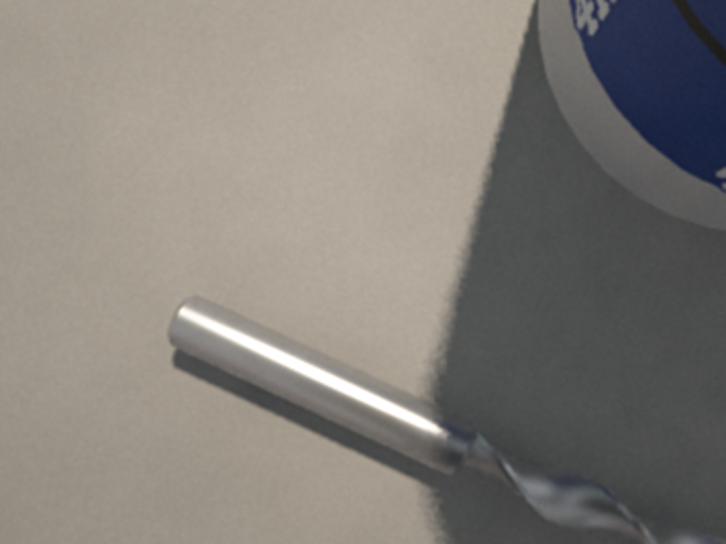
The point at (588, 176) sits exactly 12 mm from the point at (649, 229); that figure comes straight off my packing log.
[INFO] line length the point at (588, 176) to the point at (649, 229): 12 mm
